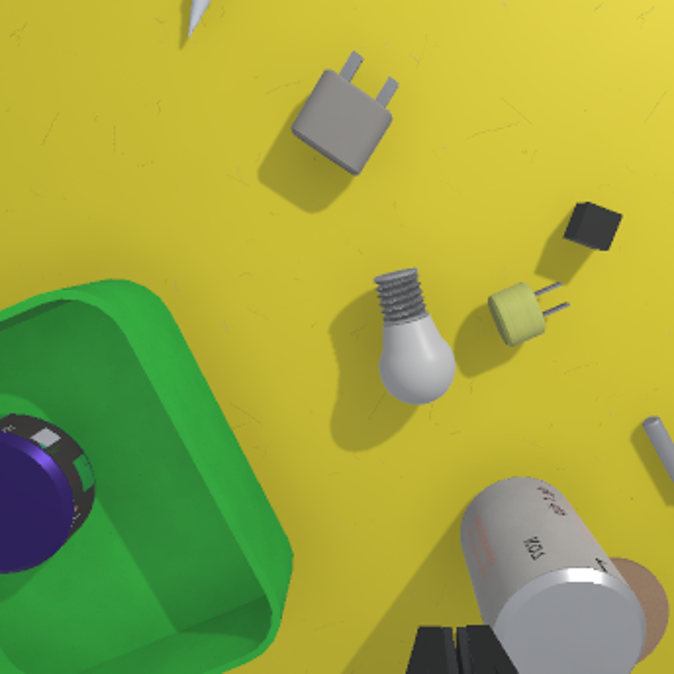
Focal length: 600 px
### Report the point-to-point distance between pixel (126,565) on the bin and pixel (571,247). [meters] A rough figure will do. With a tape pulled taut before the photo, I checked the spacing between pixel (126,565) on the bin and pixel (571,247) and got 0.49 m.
I'll go with the given 0.49 m.

